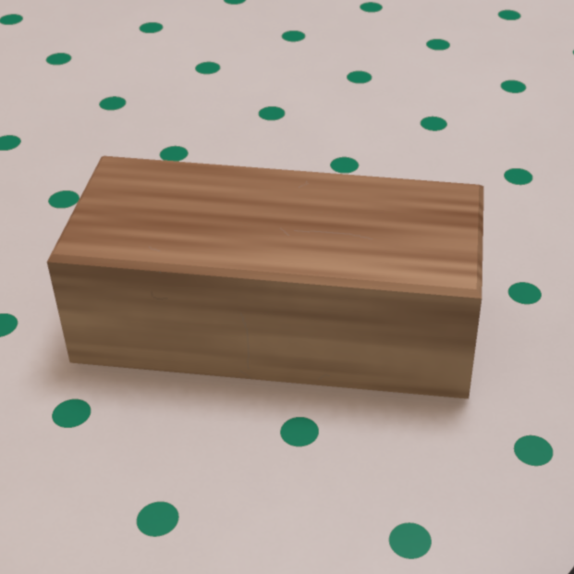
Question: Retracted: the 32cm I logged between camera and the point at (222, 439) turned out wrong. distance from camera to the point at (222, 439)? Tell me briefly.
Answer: Around 22cm.

